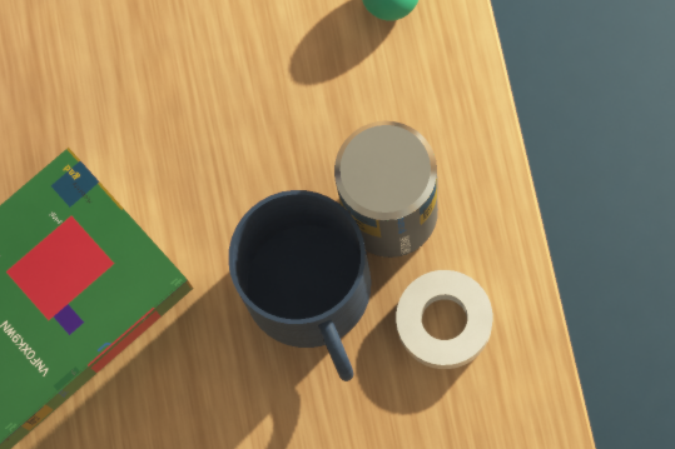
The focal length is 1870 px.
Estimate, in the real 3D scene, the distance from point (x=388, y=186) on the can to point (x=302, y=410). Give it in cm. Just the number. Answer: 18.7
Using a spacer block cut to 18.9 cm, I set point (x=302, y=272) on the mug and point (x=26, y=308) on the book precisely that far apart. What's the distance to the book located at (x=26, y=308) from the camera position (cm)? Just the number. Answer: 127.7
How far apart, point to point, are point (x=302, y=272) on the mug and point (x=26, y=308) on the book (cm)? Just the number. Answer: 18.9
